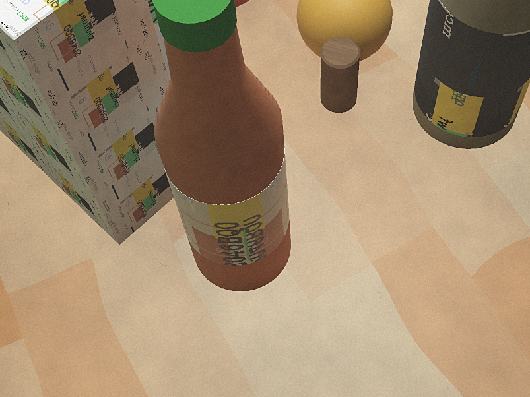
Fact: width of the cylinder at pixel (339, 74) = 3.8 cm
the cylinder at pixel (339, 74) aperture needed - 3.8 cm
